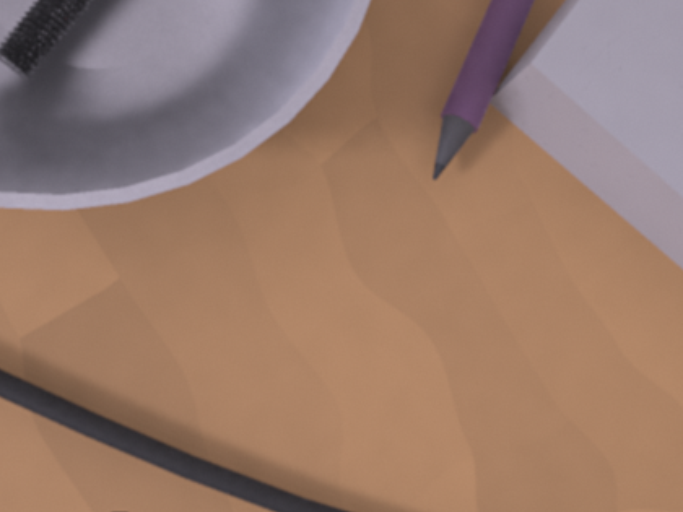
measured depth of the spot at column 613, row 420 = 22.3 cm.
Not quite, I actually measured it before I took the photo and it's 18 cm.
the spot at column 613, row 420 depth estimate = 18 cm.
